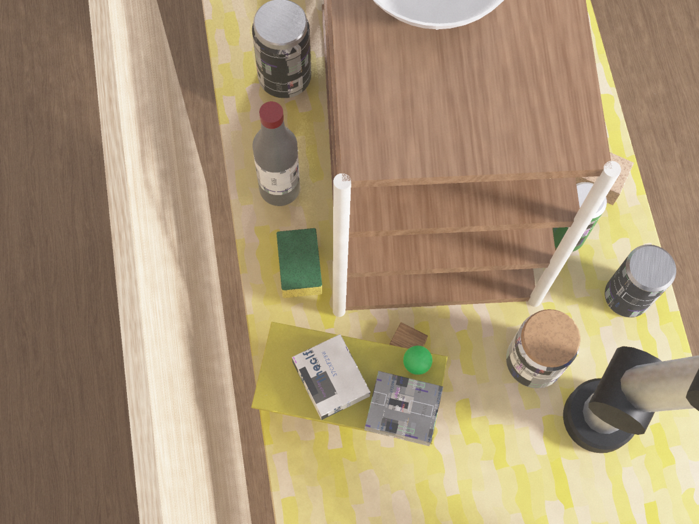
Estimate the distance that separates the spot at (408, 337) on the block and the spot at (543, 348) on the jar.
Looks like 7.6 inches.
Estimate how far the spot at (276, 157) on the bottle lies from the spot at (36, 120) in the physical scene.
Around 53.7 inches, point to point.
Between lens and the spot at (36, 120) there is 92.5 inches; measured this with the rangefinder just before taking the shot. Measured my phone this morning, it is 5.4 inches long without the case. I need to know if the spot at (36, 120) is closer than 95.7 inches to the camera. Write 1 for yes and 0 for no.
1
